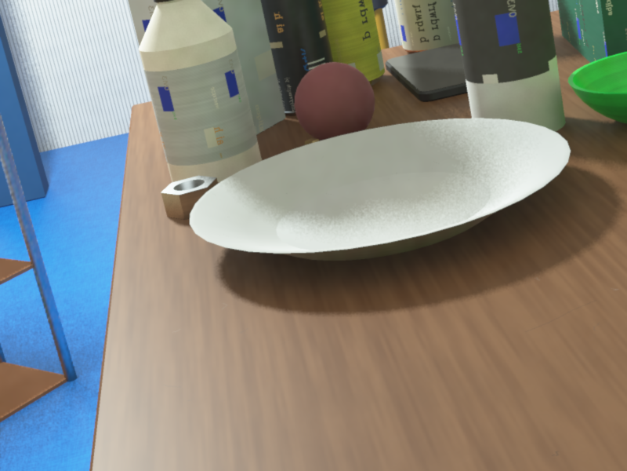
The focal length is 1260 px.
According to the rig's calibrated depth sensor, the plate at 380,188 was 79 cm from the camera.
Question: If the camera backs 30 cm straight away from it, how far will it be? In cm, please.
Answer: It works out to 109 cm.

